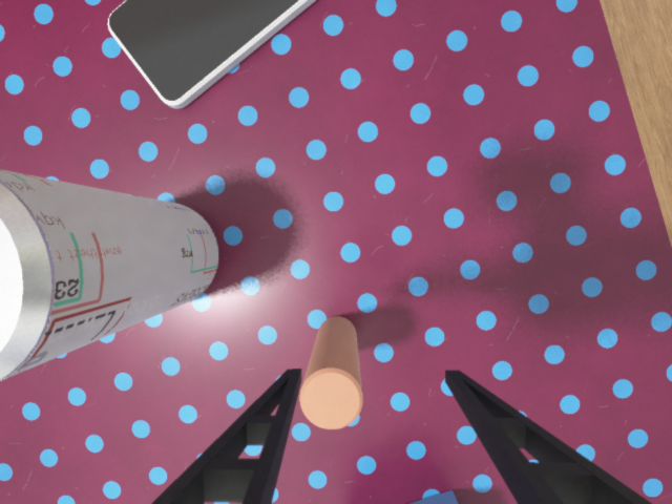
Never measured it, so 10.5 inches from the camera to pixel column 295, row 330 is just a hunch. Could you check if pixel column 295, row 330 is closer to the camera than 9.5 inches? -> yes
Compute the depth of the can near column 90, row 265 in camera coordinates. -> about 3.9 inches
